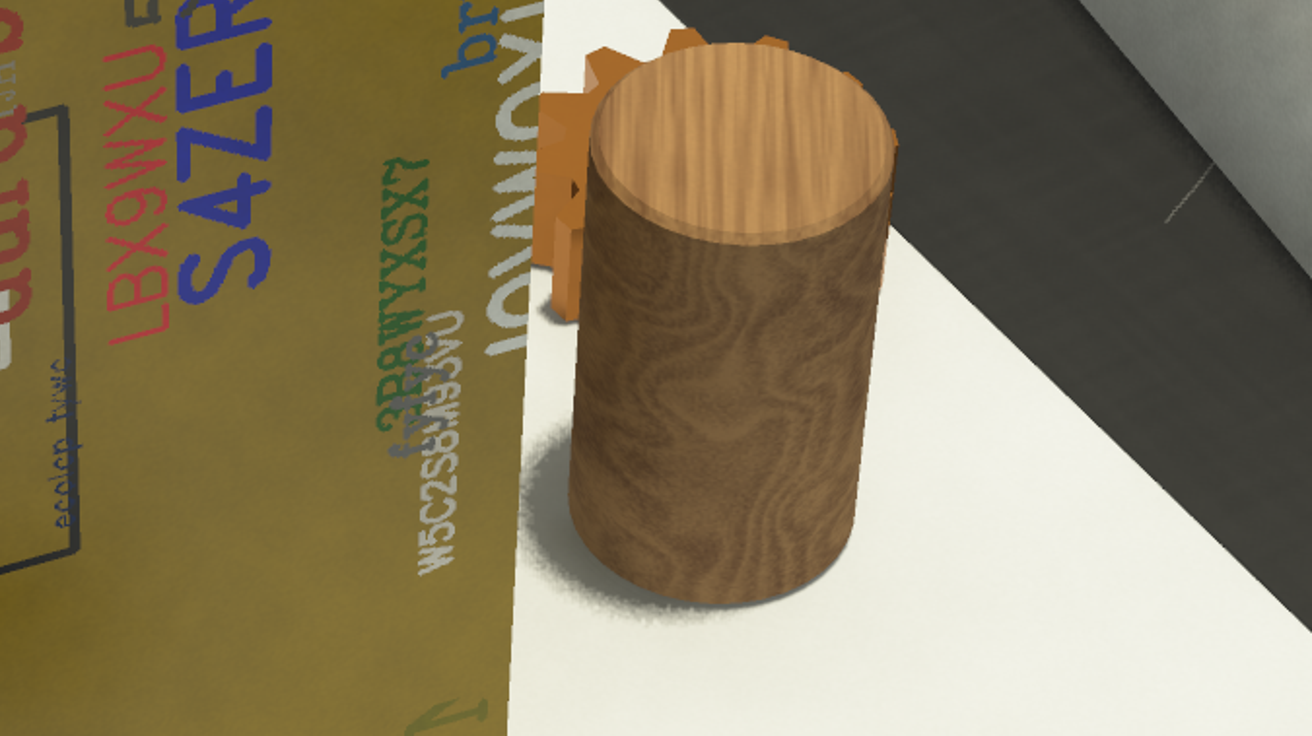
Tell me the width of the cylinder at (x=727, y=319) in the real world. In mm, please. 35 mm
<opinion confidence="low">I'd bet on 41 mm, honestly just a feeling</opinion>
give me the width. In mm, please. 35 mm
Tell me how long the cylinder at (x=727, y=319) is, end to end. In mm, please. 70 mm
